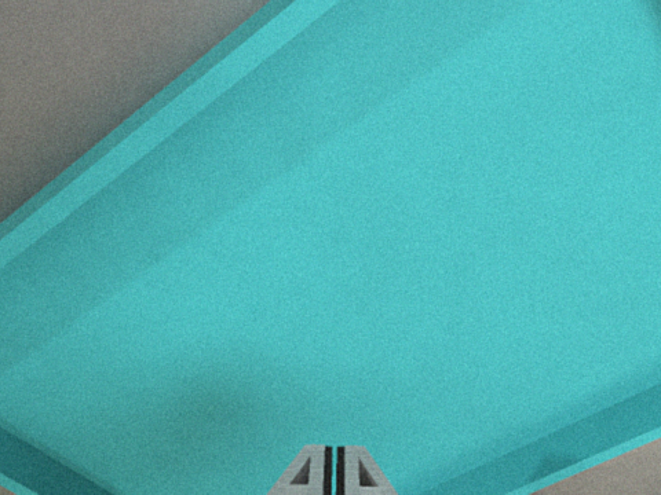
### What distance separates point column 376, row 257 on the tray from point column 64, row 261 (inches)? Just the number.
3.2

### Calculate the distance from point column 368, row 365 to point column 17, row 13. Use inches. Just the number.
5

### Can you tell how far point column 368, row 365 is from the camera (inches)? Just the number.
7.6

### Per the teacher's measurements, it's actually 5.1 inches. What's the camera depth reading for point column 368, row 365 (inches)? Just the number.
5.1

